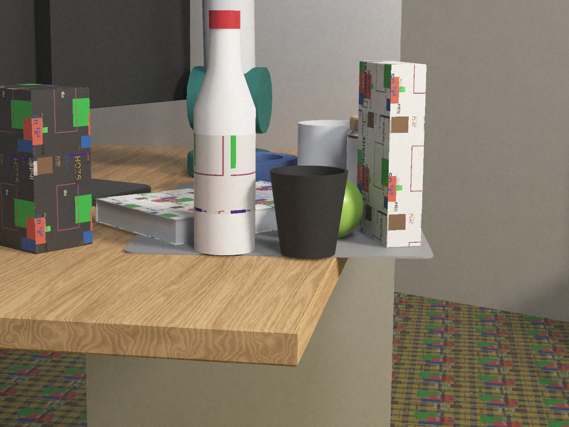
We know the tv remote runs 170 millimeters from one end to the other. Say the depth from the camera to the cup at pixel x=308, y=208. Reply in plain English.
The range from the camera to the cup at pixel x=308, y=208 is 1015 millimeters.
